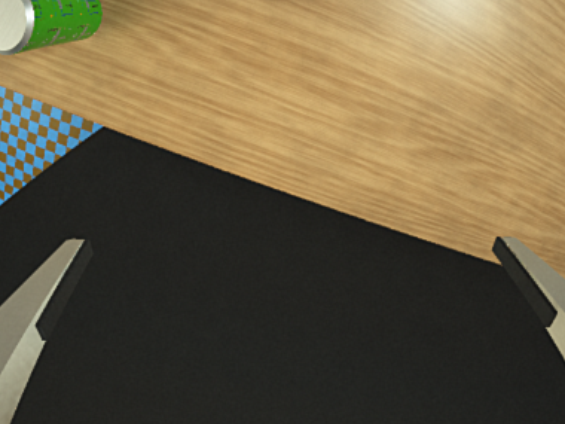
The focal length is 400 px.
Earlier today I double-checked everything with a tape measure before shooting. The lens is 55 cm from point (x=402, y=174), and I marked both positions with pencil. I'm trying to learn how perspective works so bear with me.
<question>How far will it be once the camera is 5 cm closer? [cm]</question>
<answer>50 cm.</answer>
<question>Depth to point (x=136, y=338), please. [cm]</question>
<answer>~69.2 cm.</answer>
